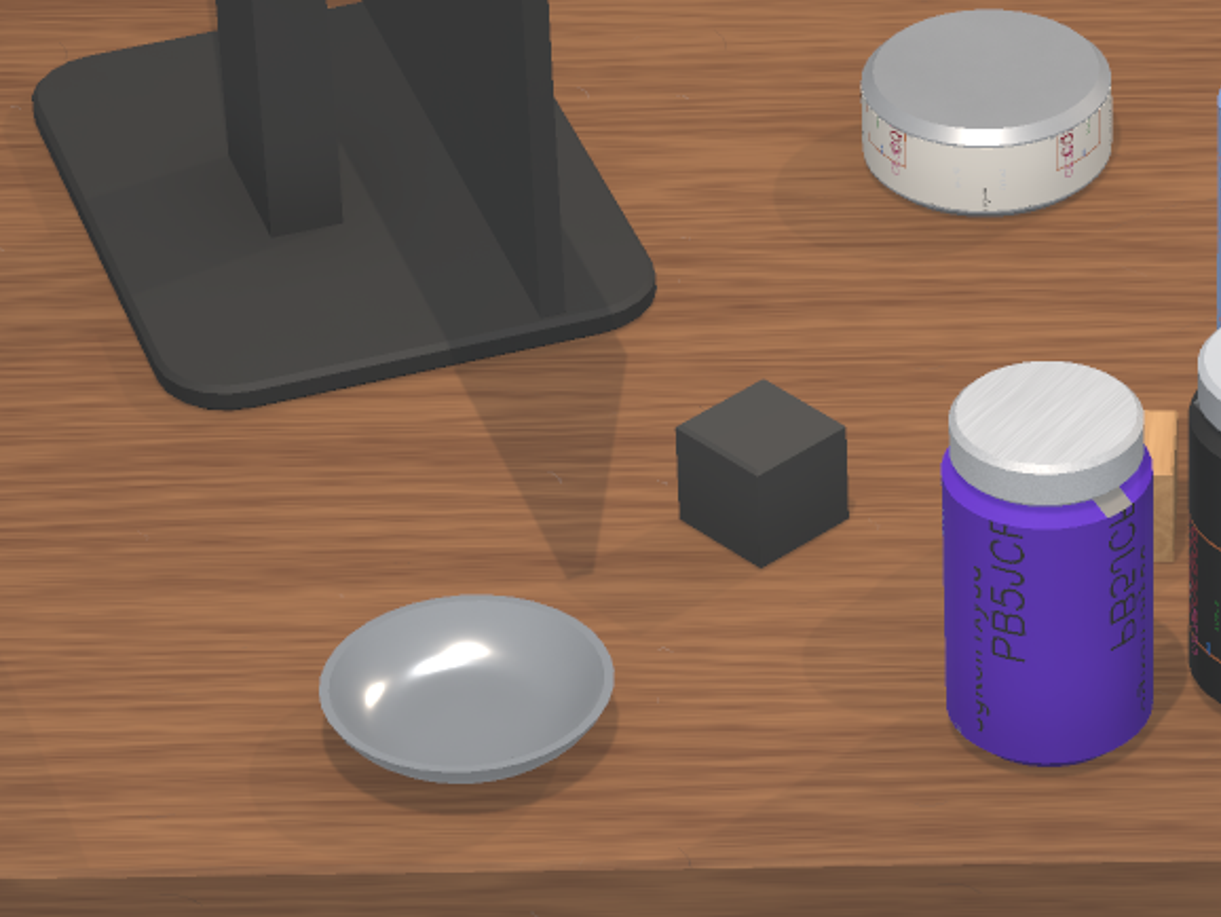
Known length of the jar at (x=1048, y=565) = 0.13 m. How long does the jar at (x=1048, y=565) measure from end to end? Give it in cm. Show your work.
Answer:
Actual size ~ 13.0 cm (your figure)
So the length is 13.0 cm.
